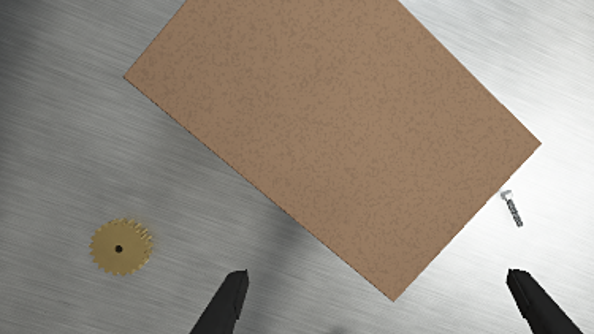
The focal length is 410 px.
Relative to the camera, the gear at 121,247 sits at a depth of 359 millimeters.
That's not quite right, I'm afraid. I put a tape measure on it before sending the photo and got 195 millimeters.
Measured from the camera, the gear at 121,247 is 195 millimeters away.
